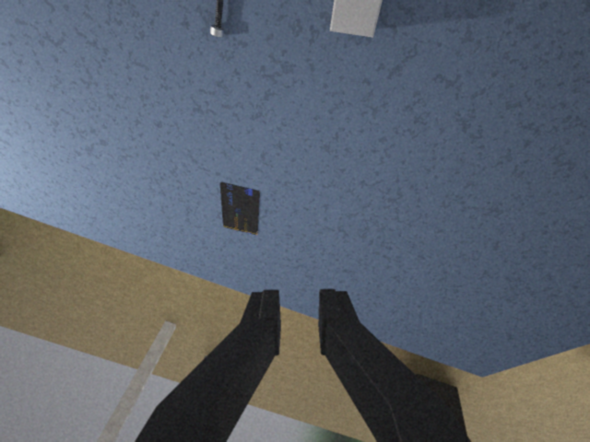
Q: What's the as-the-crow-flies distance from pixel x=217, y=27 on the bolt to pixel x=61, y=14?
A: approximately 15.7 centimeters
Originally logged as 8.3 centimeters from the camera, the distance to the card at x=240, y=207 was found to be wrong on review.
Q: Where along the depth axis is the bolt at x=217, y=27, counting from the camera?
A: approximately 22.8 centimeters
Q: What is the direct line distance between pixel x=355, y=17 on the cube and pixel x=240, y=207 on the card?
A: approximately 25.5 centimeters
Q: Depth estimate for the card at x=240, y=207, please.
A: approximately 37.8 centimeters
